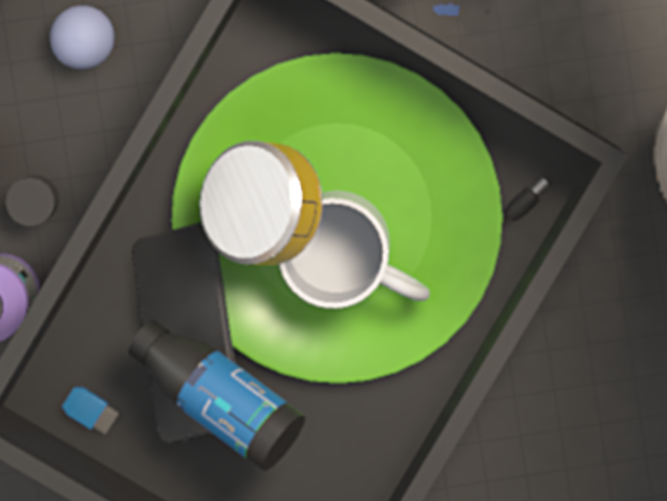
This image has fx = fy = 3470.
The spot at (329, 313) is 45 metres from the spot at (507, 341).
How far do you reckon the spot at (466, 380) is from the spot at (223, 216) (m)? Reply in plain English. I'd say 0.21 metres.
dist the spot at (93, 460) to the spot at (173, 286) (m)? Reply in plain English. Approximately 0.14 metres.
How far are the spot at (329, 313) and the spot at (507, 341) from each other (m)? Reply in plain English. That 45 metres doesn't fit this picture. I'd estimate 0.17 metres.
